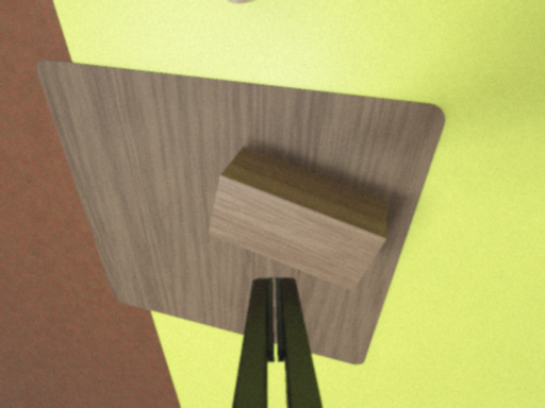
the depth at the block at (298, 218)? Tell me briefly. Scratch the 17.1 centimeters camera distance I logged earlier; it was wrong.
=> Depth: 20.9 centimeters.
